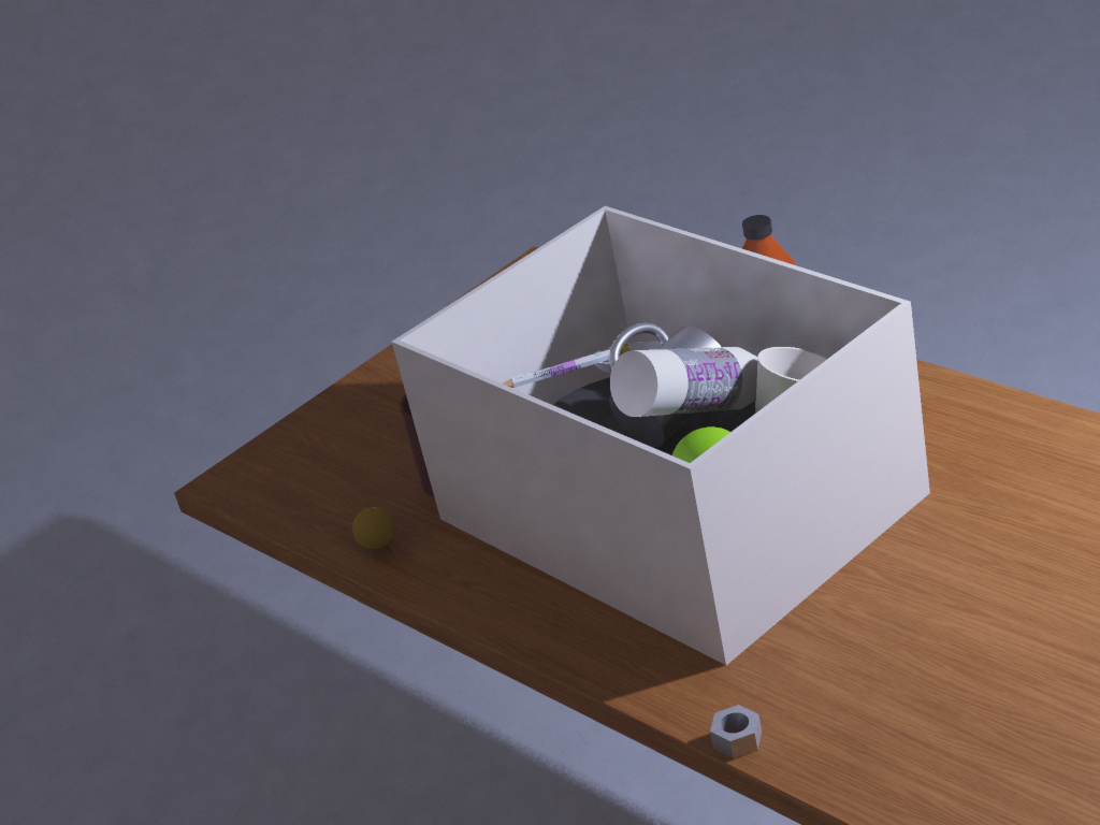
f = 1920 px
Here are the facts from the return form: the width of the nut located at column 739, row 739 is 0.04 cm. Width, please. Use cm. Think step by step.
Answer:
0.04 cm can't be right, so I'll go by the picture.
Depth ≈ 162.8 cm
Edge pixels: (711, 736), (759, 726)
Apparent span = √((759 - 711)² + (736 - 726)²) = 49 px
Actual span = depth · apparent span / focal length = 162.8 · 49 / 1920 = 4.2 cm
